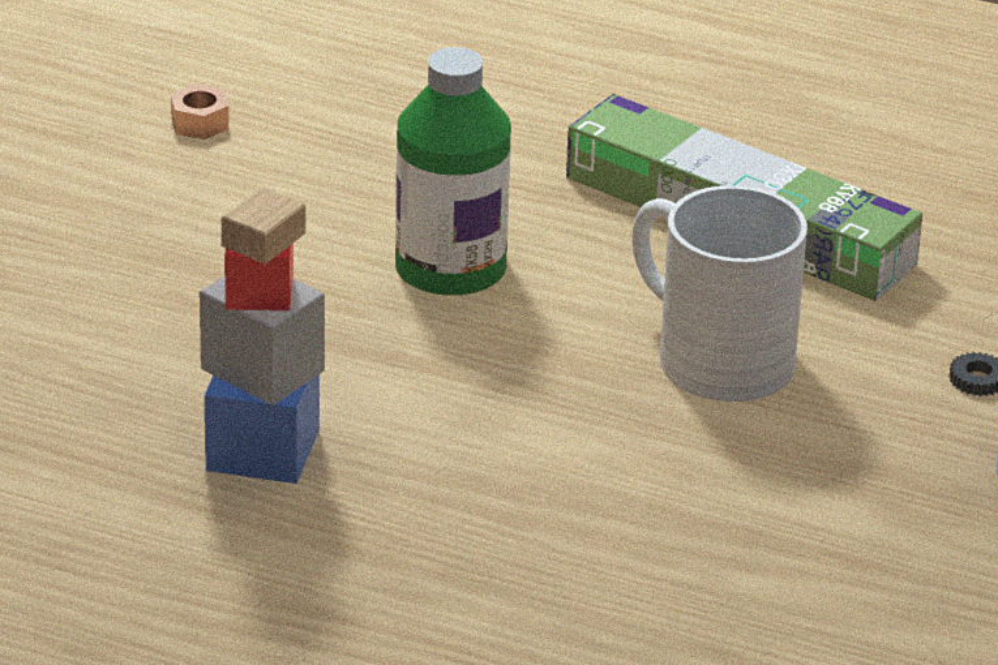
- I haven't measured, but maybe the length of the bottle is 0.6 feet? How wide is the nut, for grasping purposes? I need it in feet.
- 0.1 feet
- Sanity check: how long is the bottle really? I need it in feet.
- 0.5 feet
